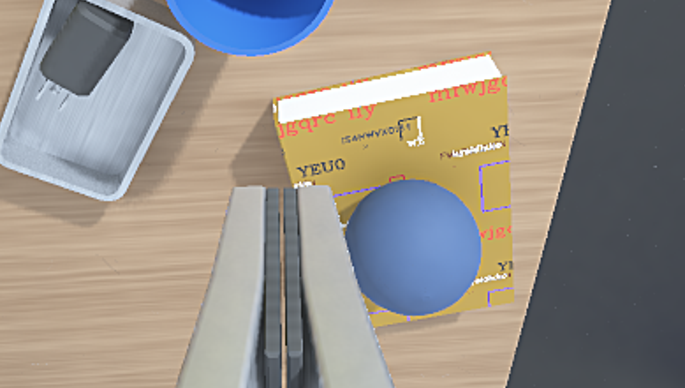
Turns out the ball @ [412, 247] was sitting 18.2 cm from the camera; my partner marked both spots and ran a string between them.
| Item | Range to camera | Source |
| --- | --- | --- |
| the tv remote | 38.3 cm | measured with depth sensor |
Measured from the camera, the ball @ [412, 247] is 18.2 cm away.
